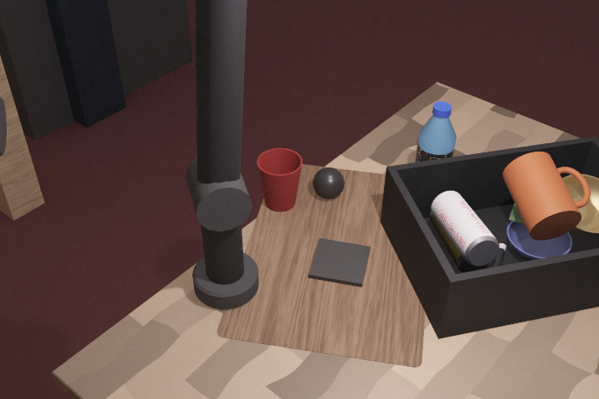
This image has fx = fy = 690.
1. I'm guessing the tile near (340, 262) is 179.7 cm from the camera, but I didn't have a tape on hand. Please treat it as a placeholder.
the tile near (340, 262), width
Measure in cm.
8.5
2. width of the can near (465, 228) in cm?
5.1
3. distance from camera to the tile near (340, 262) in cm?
110.6
